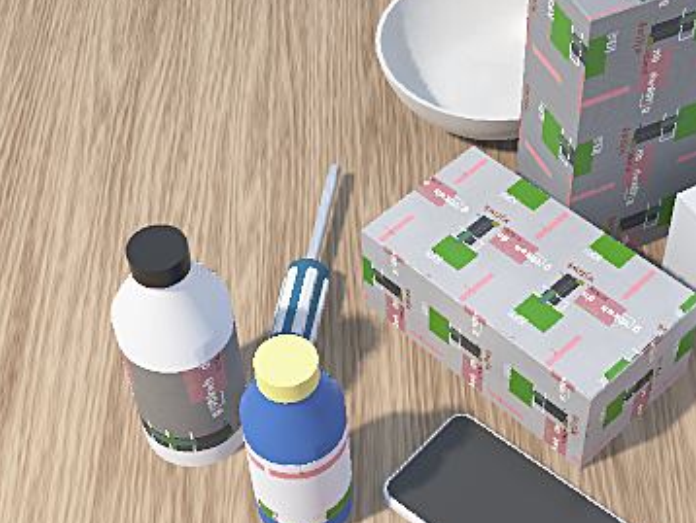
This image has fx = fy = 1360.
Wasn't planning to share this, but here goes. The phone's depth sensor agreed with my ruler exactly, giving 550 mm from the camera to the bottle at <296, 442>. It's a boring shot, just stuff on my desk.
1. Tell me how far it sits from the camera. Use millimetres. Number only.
550
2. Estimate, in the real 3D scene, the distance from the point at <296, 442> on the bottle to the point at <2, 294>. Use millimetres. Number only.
235
